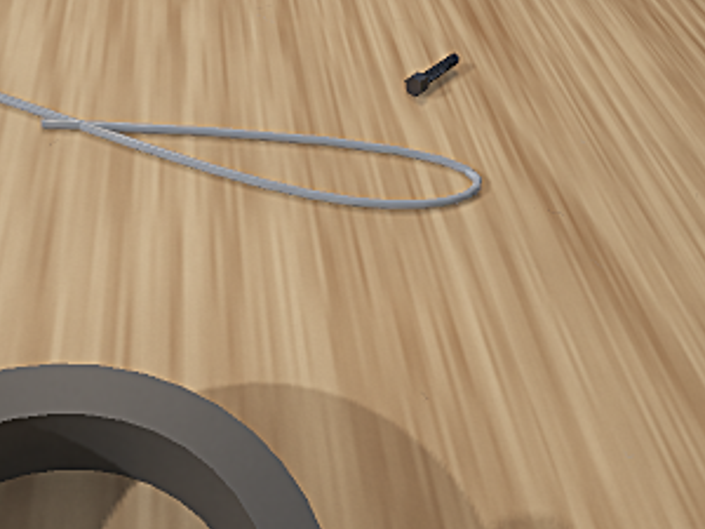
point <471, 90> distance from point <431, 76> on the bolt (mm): 21
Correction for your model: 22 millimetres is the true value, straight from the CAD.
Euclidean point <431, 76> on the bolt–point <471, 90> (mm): 22
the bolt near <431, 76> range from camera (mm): 297
